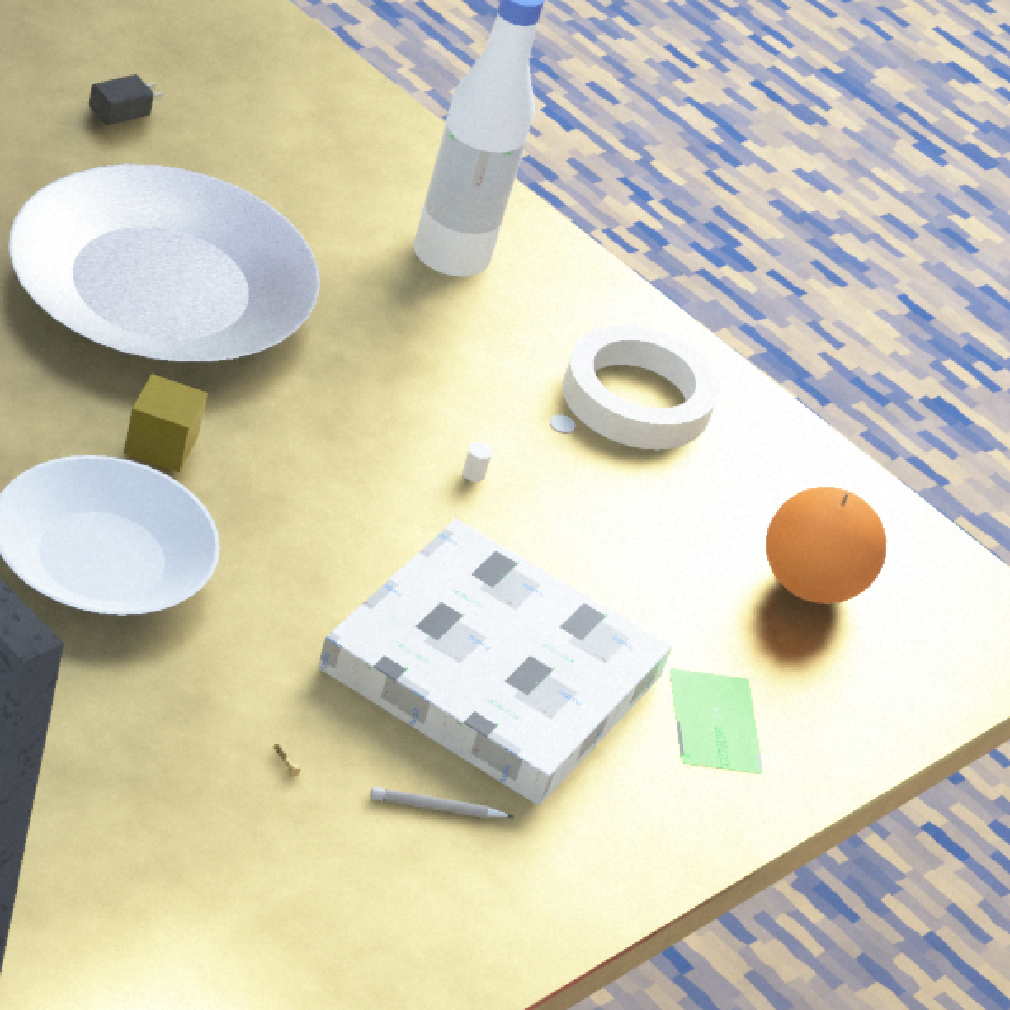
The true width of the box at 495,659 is 0.2 m.
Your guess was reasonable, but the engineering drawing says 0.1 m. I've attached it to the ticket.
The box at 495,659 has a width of 0.1 m.
